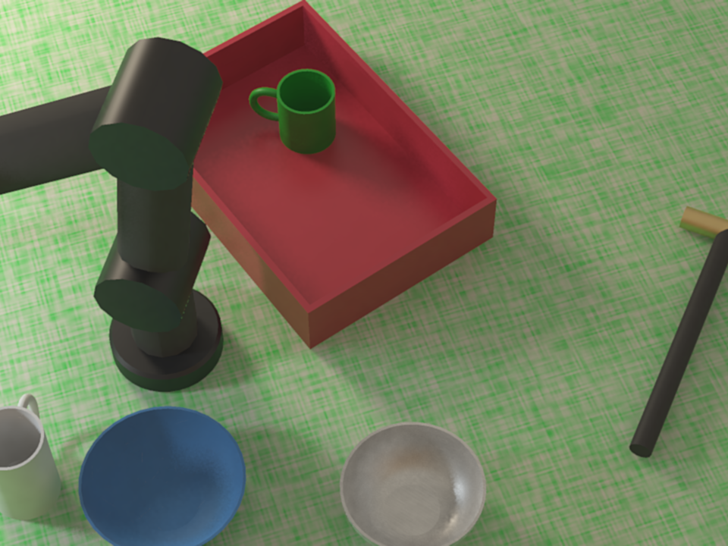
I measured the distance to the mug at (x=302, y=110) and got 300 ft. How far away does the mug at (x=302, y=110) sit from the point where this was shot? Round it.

Roughly 7 ft. The 300 ft figure must have the wrong number or unit.

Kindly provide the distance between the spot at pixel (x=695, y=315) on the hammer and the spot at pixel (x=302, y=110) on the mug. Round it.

2 ft

